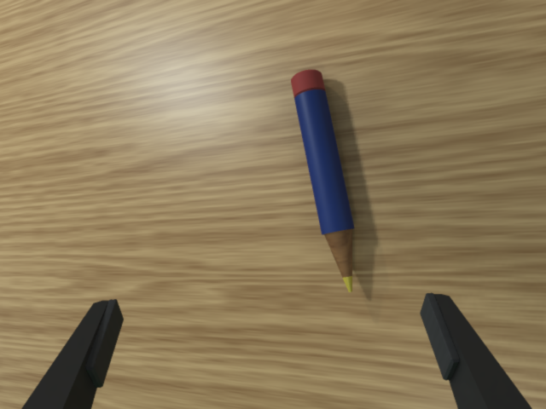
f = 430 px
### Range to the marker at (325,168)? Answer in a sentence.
The distance from the camera to the marker at (325,168) is 8 inches.

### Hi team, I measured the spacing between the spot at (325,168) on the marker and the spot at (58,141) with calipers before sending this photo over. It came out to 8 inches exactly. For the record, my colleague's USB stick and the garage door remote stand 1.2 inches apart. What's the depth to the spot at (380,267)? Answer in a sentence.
Relative to the camera, the spot at (380,267) sits at a depth of 8 inches.

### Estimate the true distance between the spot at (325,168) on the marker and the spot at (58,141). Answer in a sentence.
As the crow flies, the spot at (325,168) on the marker to the spot at (58,141) is 8 inches.

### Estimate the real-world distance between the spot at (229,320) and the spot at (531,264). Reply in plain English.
Straight-line distance, the spot at (229,320) to the spot at (531,264): 6 inches.

